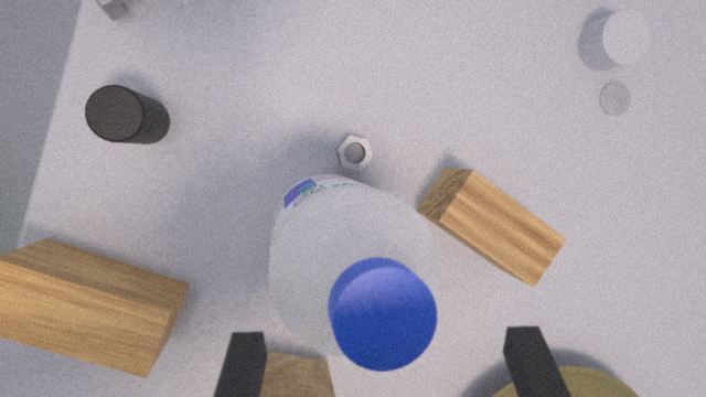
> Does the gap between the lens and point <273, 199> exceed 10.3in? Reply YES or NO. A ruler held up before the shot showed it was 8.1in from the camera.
NO
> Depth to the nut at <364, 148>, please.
It's 8in away.
